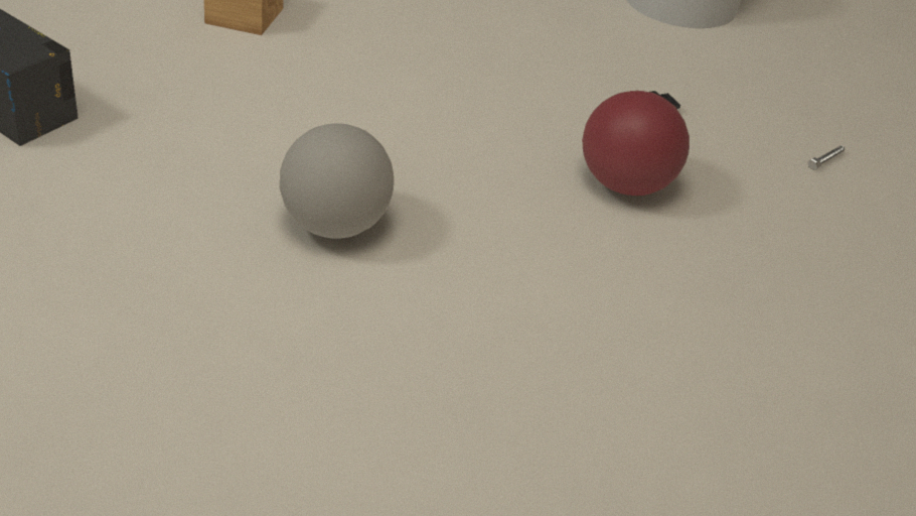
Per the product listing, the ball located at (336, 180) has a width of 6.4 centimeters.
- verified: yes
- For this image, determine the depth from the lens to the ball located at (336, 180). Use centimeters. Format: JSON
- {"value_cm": 56.5}
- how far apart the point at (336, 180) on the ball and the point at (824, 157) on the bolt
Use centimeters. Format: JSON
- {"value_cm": 35.5}
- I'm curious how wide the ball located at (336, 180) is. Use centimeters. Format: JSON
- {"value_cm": 6.4}
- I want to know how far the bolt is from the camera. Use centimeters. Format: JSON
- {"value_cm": 70.6}
